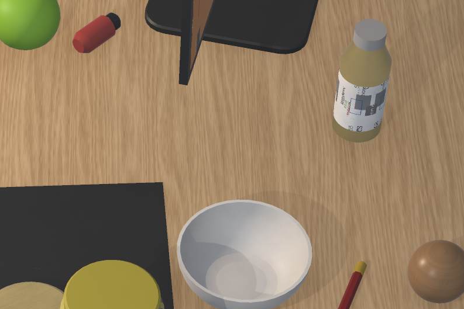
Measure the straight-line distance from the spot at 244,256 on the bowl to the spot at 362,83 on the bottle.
Roughly 0.2 m.
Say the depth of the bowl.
Roughly 1.63 m.
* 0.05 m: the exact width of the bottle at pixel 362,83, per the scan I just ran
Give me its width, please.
0.05 m.
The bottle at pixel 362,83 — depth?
Roughly 1.79 m.
